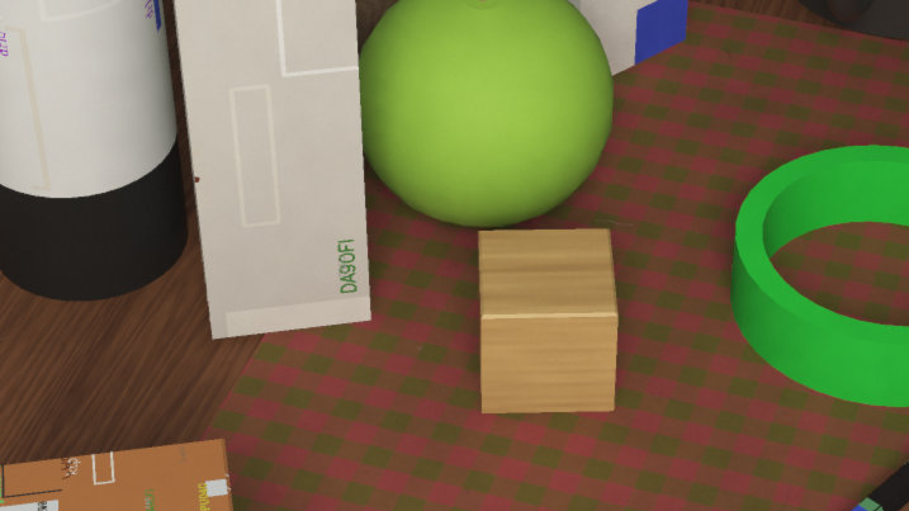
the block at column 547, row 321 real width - 1.5 inches
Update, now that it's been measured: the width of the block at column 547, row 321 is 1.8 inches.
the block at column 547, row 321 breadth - 1.8 inches
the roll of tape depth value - 30.6 inches
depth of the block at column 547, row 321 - 29.9 inches
